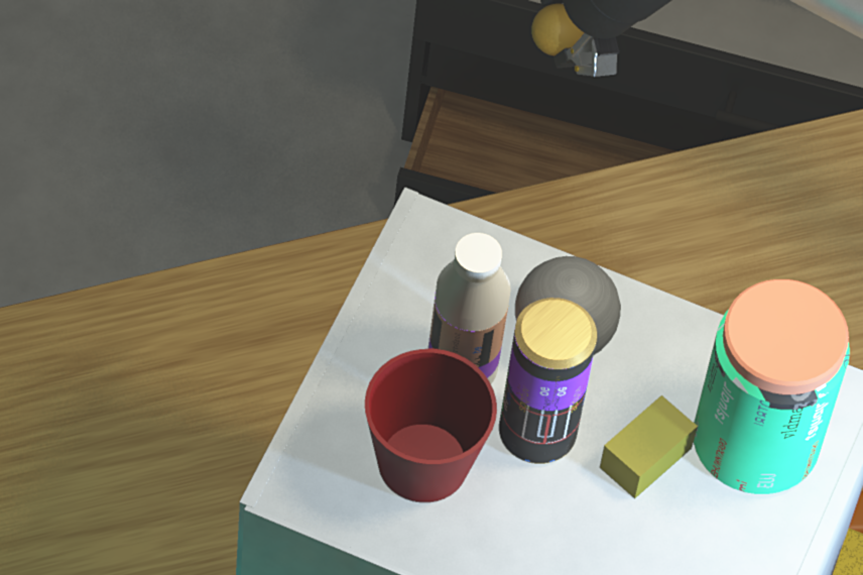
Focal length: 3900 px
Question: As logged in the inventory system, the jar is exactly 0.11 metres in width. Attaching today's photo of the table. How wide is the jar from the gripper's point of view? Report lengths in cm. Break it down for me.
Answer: Actual size ≈ 11.0 cm (your figure)
No estimate is needed, so the answer is 11.0 cm.
